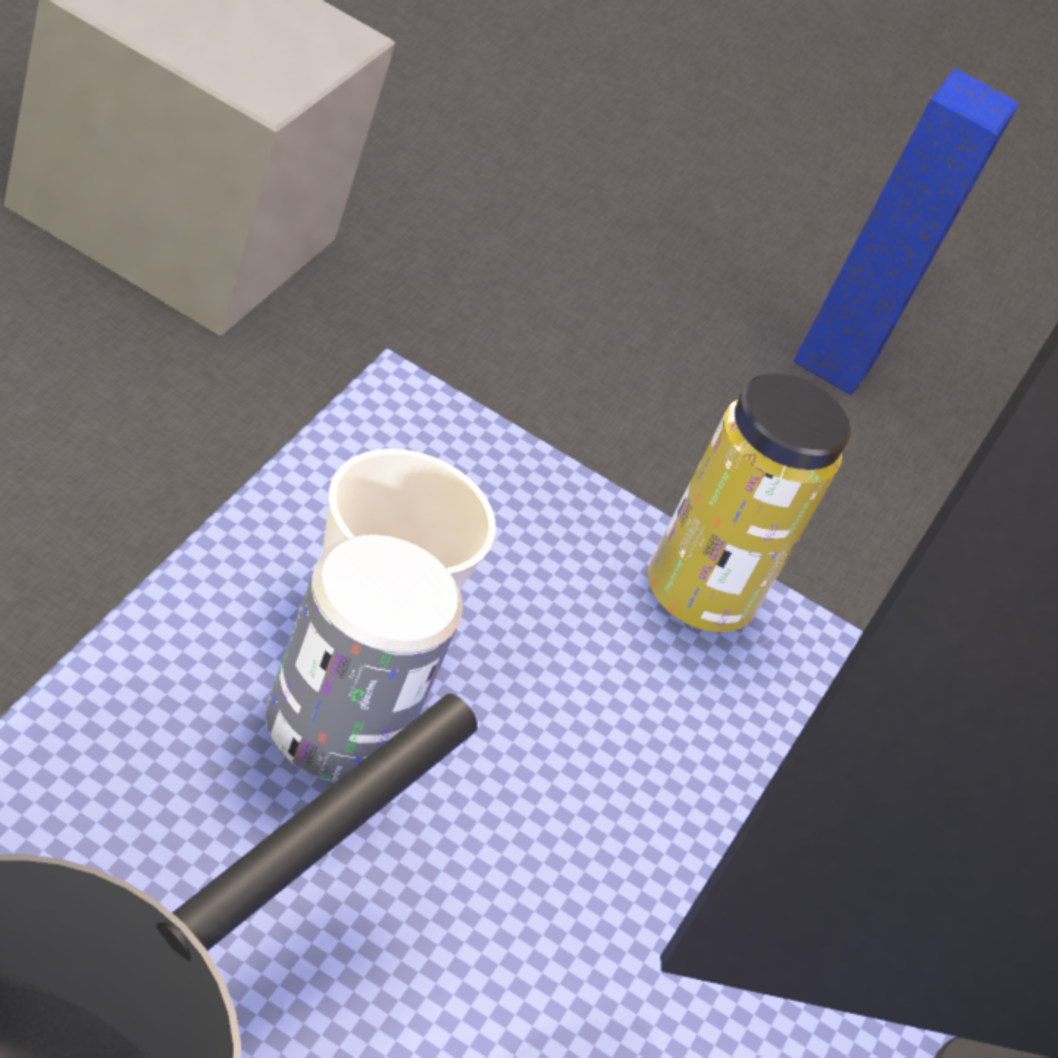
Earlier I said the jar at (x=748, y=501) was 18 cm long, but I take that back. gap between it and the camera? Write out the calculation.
Physical span ≈ 15.4 cm
Endpoints: (680, 619), (813, 385)
Span in pixels = √((813 − 680)² + (619 − 385)²) = 269 px
Focal length ≈ 2140 px
Distance = focal length × physical span / span in pixels = 2140 × 15.4 / 269 = 122.5 cm
